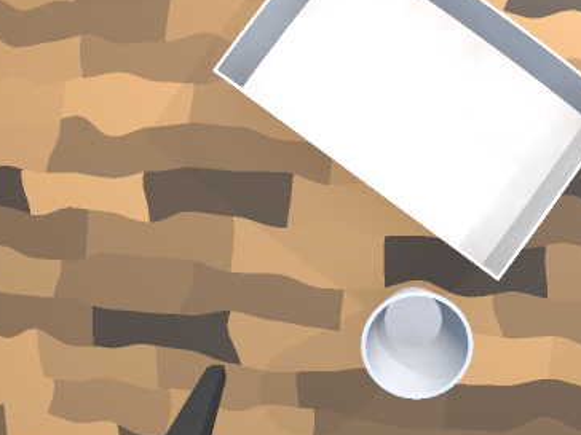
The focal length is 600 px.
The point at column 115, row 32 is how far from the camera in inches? 19.4 inches
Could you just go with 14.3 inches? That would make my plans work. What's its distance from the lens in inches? 19.4 inches
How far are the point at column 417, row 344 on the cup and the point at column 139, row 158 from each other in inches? 10.7 inches
